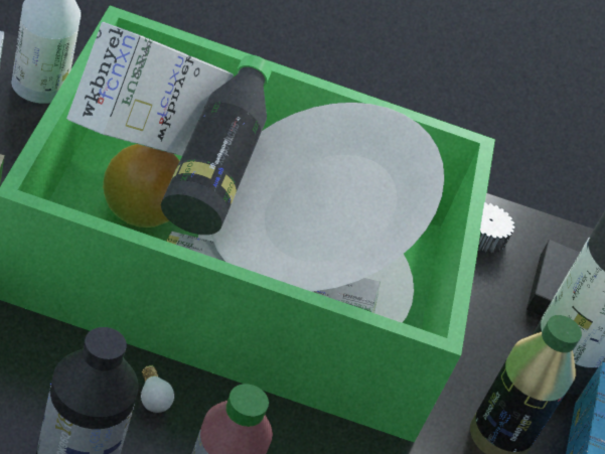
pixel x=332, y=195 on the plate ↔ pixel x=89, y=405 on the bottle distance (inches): 13.1
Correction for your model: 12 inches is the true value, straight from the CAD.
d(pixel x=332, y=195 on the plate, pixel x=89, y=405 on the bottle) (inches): 12
